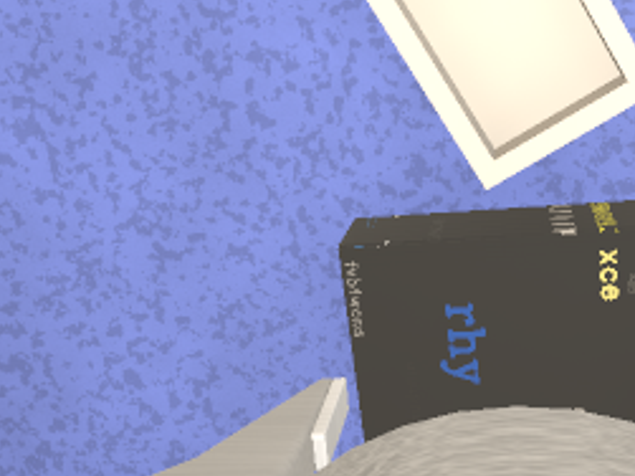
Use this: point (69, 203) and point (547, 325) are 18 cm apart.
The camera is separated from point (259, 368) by 33 cm.
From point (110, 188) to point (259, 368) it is 9 cm.
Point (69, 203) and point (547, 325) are 18 cm apart.
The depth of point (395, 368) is 28 cm.
